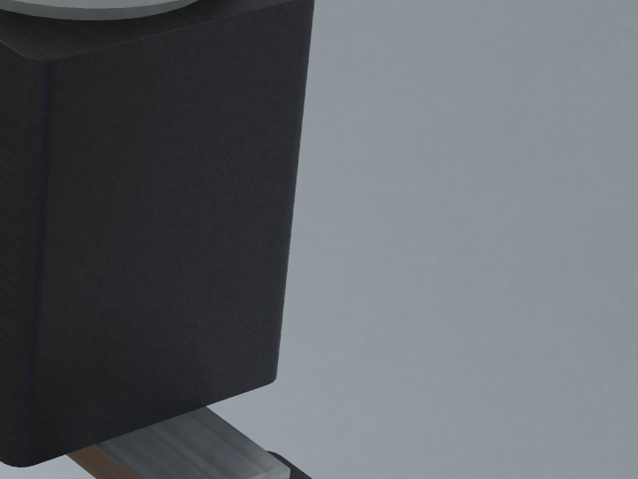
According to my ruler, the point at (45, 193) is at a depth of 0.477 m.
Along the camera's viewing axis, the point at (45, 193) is 0.477 m out.
